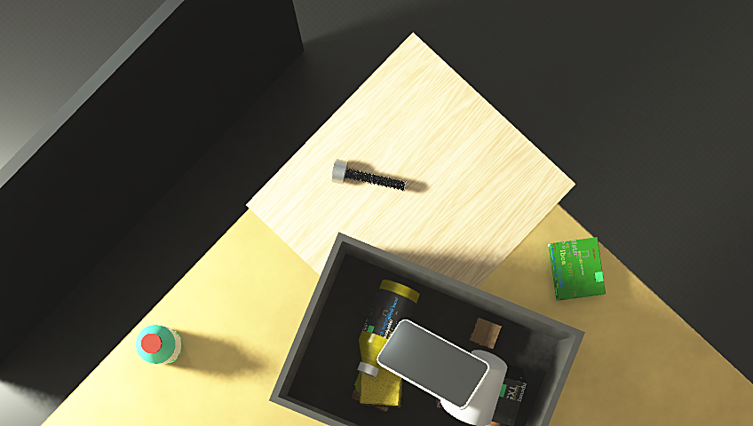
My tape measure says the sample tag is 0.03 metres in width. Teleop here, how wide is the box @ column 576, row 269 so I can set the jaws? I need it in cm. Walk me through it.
Distance ≈ 244.7 cm
Opposite edges: (553, 272), (601, 265)
Apparent size = √((601 - 553)² + (272 - 265)²) = 49 px
Focal length ≈ 1580 px
Real size = distance × apparent size / focal length = 244.7 × 49 / 1580 = 7.6 cm
